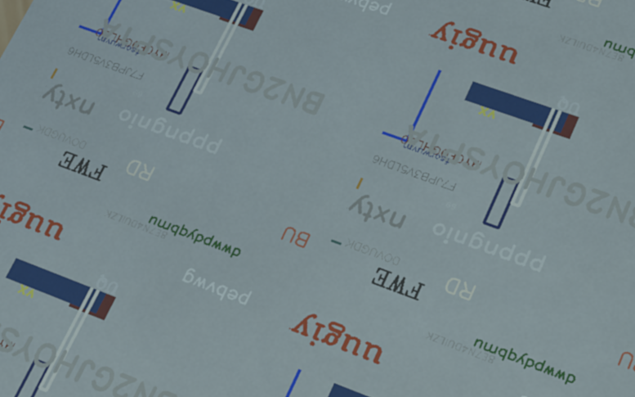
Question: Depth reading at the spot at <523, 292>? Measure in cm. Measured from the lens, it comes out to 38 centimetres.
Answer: 38 centimetres.

